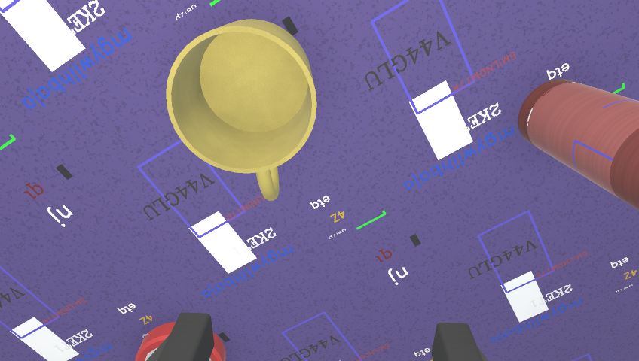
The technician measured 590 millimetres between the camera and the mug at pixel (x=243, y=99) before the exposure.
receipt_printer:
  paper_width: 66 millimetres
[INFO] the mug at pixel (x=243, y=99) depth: 590 millimetres
